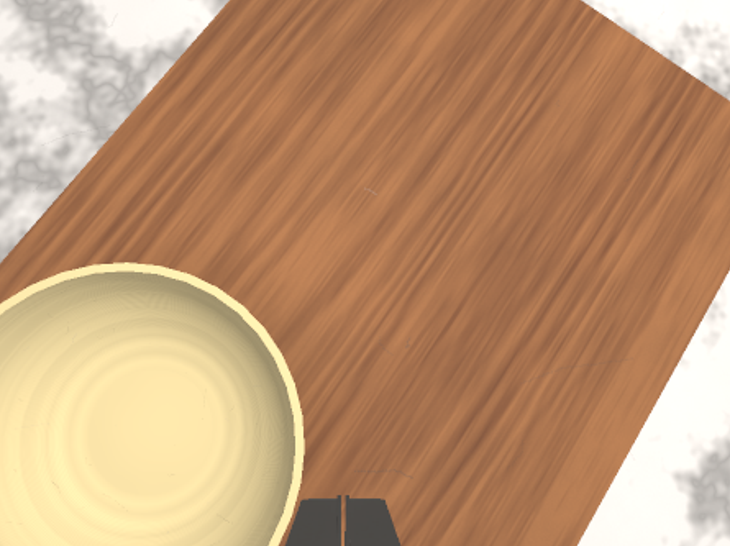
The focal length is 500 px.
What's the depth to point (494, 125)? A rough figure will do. 9 inches
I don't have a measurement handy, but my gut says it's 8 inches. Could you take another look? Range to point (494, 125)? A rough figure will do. 9 inches
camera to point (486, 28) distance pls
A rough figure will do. 10 inches
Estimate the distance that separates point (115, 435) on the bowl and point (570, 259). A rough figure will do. 8 inches
